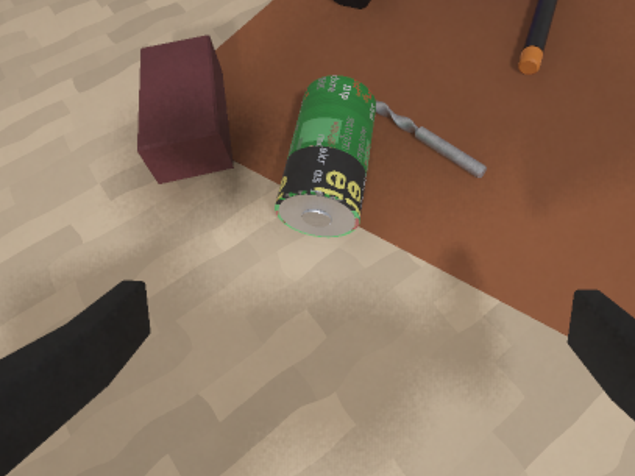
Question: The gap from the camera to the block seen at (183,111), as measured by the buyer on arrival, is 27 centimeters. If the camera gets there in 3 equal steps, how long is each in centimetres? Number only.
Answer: 9

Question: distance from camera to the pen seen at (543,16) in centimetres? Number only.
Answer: 31

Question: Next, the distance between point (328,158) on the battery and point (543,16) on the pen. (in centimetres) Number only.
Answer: 20

